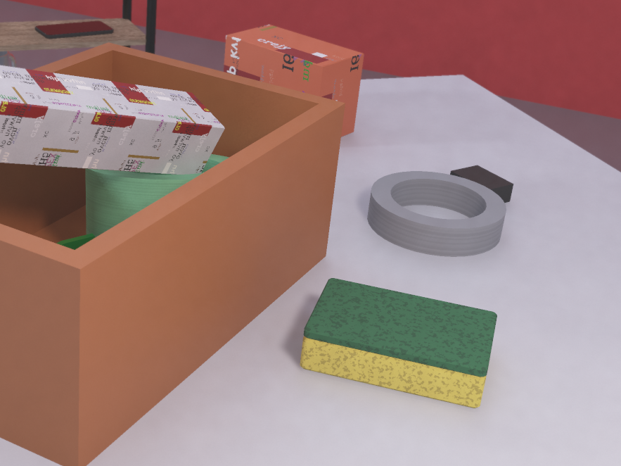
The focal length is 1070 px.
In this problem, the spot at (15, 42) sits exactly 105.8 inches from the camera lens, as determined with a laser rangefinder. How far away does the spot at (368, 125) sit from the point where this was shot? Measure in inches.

53.7 inches

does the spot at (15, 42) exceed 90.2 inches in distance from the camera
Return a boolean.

True

